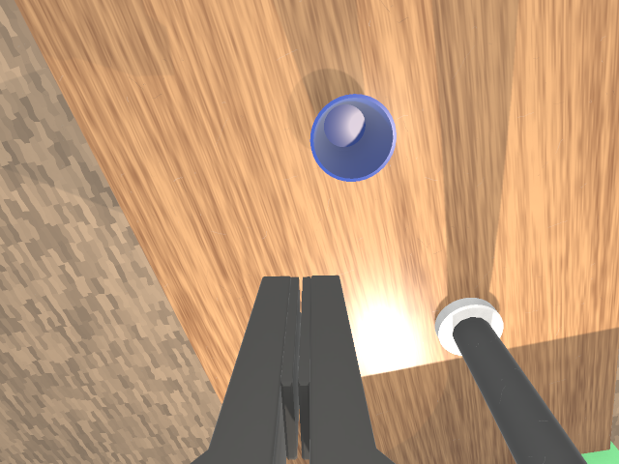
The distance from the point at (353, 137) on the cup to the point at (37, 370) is 208.1 cm.
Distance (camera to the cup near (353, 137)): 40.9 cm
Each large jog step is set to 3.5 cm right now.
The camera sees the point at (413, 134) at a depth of 41.1 cm.
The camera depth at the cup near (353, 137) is 40.9 cm.
